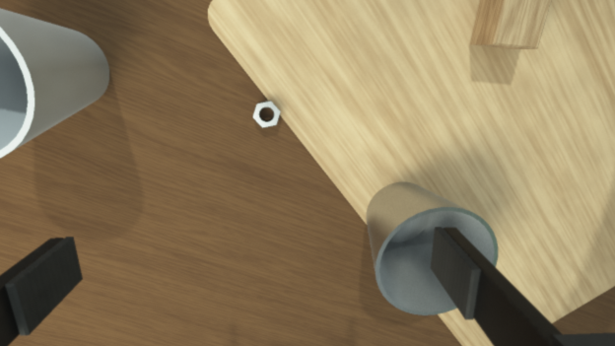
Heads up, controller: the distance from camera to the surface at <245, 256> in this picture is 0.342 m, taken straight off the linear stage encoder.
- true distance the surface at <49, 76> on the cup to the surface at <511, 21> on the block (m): 0.292
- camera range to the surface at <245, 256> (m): 0.342
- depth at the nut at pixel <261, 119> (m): 0.289
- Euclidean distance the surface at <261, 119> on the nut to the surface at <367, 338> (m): 0.263
